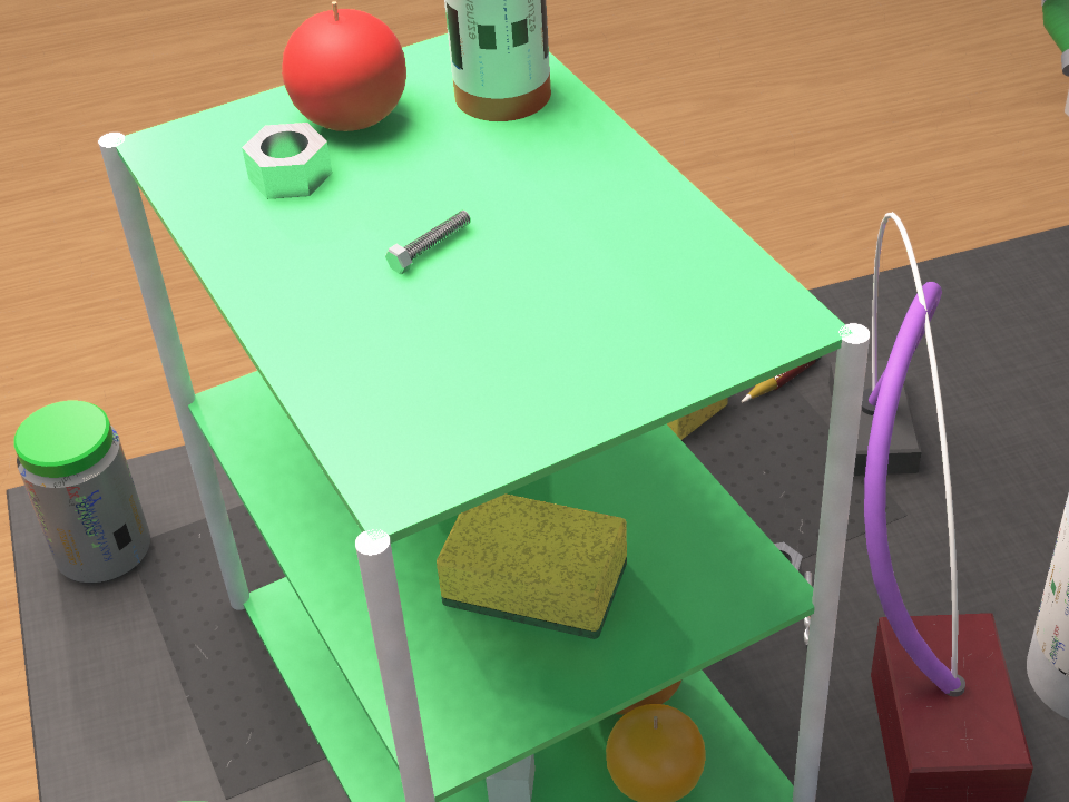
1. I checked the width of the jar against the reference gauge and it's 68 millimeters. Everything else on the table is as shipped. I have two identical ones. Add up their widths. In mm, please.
136
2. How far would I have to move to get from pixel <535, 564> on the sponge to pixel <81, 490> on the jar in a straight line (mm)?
405
